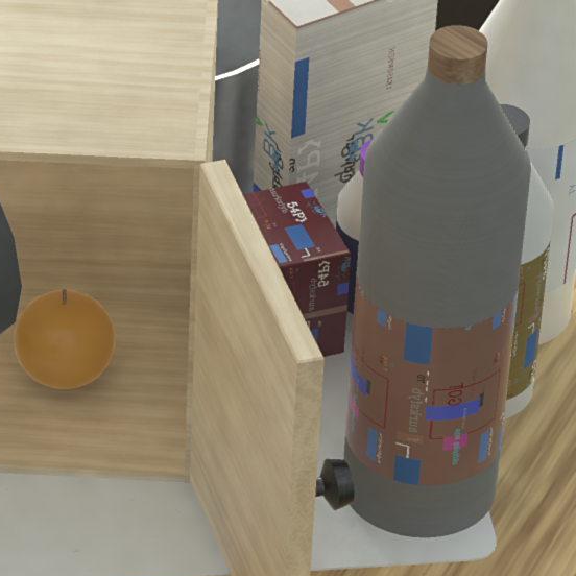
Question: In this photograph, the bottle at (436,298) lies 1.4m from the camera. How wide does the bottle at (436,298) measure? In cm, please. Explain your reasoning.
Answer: Depth = 140.0 cm (your figure)
Edges: (357, 272), (517, 290)
Span in pixels = sqrt((517 - 357)^2 + (290 - 272)^2) = 161 px
Focal length: about 3640 px
Physical span = depth * span in pixels / focal length = 140.0 * 161 / 3640 = 6.2 cm
